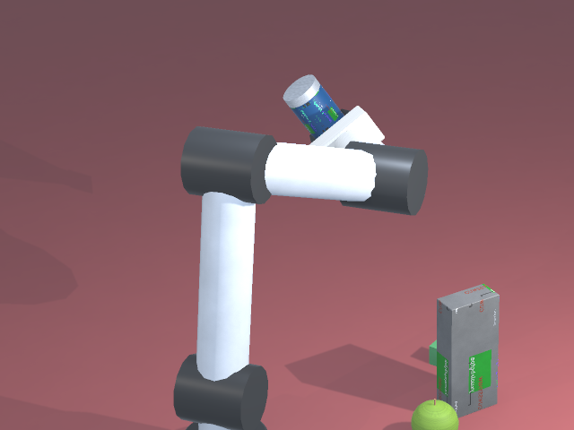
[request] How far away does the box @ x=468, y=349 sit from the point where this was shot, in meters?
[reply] 2.18
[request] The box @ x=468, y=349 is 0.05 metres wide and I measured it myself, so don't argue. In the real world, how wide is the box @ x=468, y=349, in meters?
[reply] 0.05
